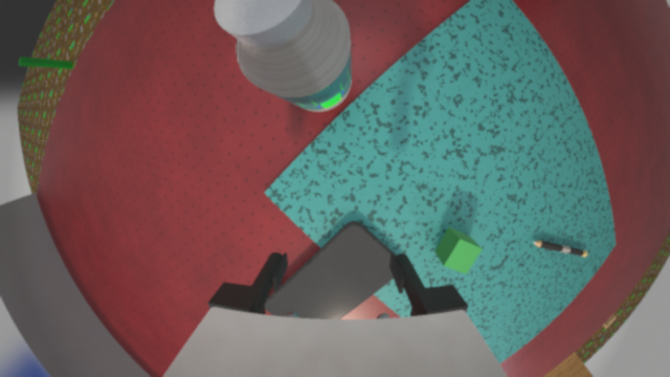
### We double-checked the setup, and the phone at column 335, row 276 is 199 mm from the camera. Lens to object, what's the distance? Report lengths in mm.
199 mm

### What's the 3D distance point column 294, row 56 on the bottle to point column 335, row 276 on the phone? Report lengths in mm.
around 176 mm

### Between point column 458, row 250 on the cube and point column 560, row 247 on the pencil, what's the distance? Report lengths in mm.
around 157 mm

